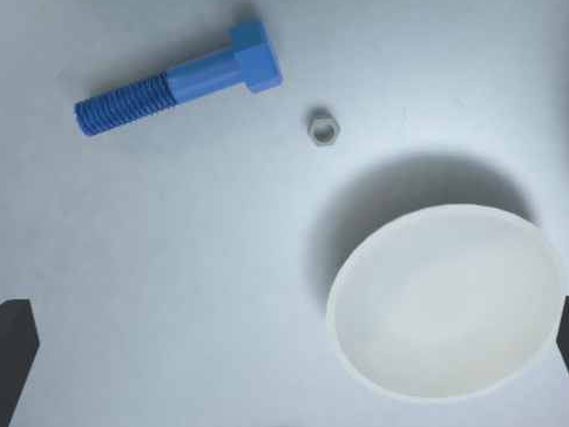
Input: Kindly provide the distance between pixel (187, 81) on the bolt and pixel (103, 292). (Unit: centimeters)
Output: 9.6 centimetres
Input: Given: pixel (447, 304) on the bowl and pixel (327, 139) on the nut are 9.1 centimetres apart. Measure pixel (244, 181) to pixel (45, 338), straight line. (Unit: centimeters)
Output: 11.6 centimetres
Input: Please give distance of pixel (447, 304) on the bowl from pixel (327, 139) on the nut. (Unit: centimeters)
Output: 9.1 centimetres
